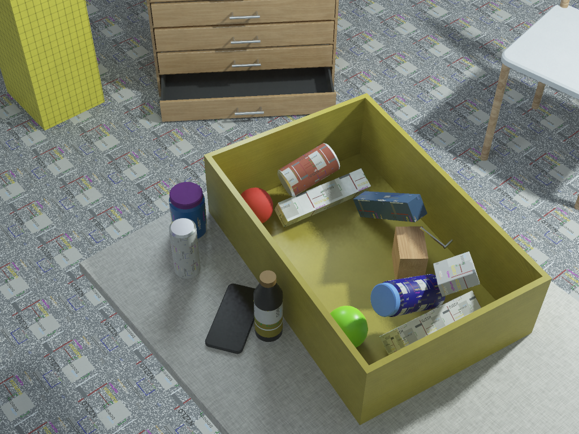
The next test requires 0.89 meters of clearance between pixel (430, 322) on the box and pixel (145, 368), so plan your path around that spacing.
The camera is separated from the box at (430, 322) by 1.58 meters.
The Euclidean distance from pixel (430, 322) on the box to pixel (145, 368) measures 1.21 meters.
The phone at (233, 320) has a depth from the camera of 1.68 meters.
